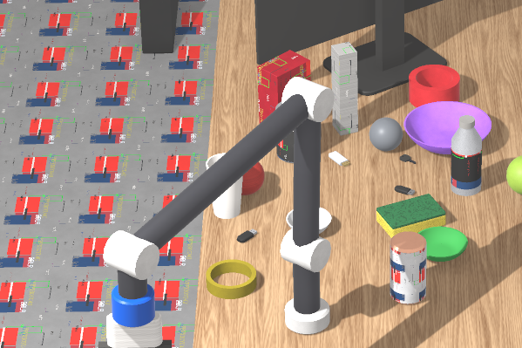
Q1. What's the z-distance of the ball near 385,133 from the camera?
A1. 530 centimeters

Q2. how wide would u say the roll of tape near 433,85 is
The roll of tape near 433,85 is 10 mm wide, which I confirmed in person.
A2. Roughly 10 centimeters. The 10 mm figure must have the wrong number or unit.

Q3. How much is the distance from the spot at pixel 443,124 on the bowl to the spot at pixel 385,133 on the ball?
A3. 16 centimeters

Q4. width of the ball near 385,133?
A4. 6 centimeters

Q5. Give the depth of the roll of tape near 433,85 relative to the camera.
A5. 554 centimeters

